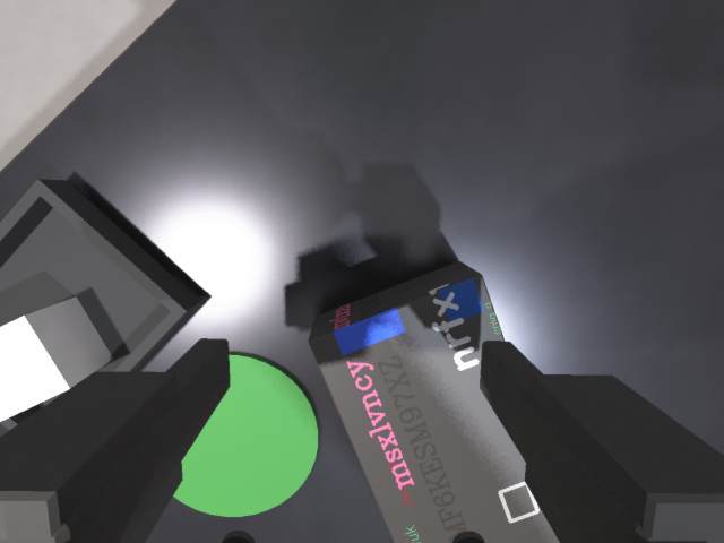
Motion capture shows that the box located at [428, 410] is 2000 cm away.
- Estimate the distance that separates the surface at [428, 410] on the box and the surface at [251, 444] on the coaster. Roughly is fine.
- 10 cm
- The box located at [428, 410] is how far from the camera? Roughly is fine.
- That 2000 cm doesn't fit this picture. I'd estimate 19 cm.
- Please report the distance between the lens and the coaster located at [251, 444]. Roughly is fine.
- 23 cm
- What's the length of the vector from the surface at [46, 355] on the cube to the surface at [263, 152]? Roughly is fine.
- 12 cm
